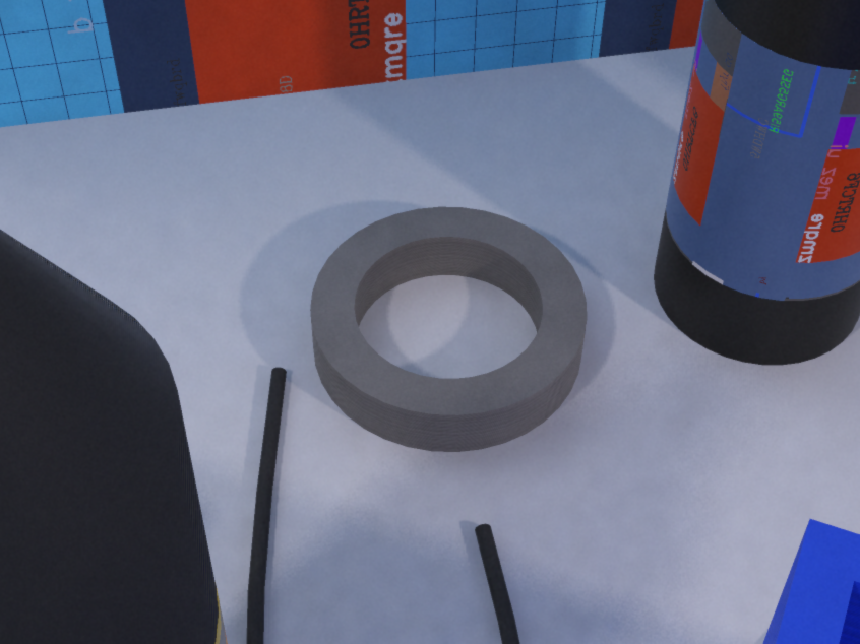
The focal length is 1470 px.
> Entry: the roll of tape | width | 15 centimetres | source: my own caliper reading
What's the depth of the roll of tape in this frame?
77.7 centimetres.
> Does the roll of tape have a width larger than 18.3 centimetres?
No.
